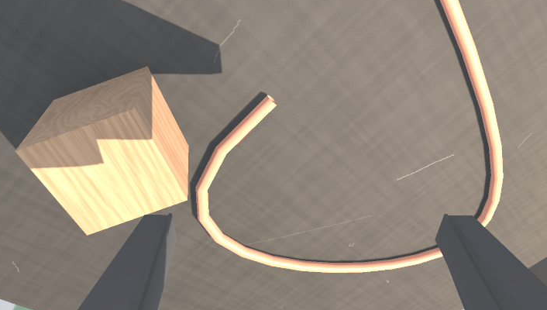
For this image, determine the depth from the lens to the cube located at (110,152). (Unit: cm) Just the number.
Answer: 11.1
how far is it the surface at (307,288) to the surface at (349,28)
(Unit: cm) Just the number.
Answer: 15.4
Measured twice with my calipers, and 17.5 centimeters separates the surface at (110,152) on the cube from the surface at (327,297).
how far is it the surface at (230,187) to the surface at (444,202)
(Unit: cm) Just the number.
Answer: 12.1
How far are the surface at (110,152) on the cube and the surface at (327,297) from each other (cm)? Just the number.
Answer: 17.5
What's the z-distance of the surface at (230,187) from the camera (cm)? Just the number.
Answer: 17.5
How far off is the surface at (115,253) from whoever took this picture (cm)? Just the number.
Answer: 18.4
